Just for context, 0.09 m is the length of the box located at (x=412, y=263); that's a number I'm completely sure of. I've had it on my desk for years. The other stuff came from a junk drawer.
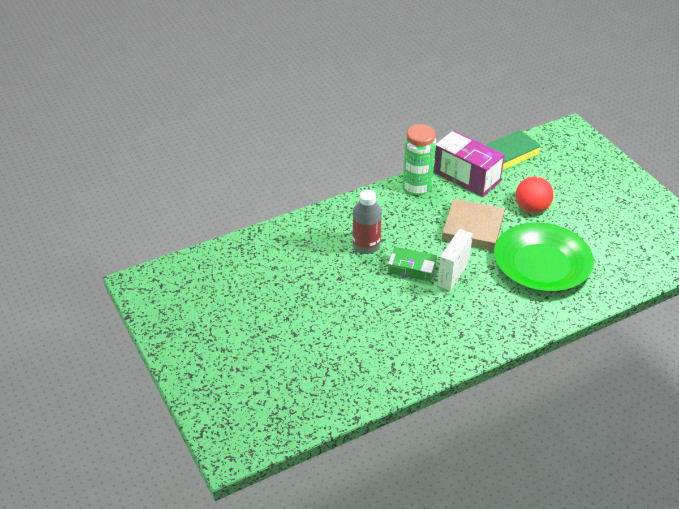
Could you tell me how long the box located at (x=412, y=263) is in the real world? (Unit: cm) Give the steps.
Actual span ~ 9.0 cm (as stated)
So the length is 9.0 cm.
